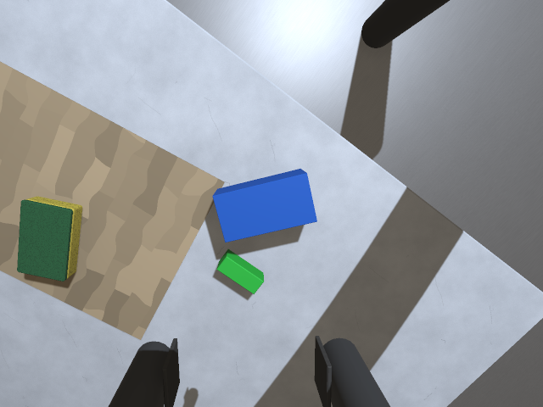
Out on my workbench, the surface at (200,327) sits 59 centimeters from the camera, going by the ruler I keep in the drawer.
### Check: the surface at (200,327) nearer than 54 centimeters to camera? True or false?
false

